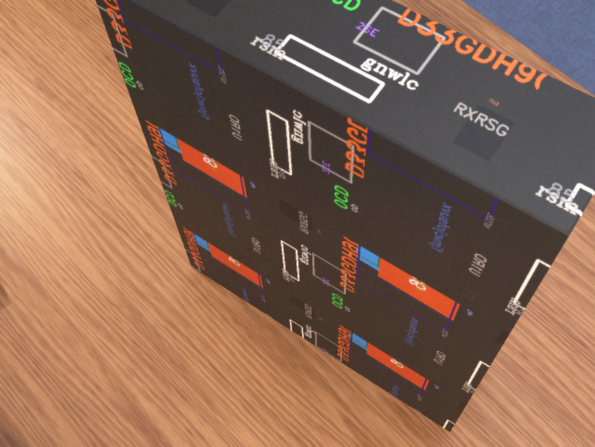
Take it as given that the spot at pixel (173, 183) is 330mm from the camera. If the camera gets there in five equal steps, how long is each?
66mm

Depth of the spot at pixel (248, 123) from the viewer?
245mm

